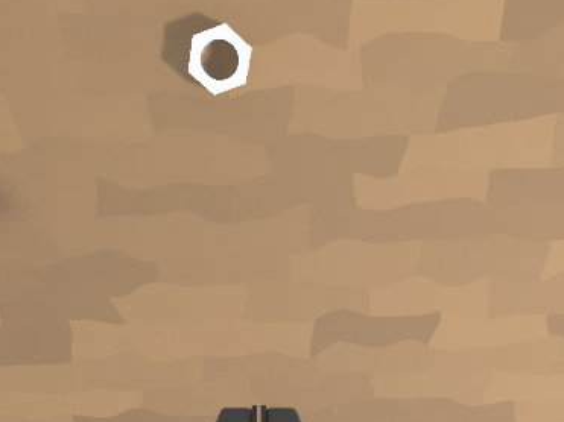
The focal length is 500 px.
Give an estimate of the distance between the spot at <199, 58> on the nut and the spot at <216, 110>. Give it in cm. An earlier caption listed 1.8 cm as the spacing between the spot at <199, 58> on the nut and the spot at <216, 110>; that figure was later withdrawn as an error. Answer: 1.7
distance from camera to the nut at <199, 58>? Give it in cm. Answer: 14.2
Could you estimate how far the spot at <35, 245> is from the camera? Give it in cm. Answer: 16.5
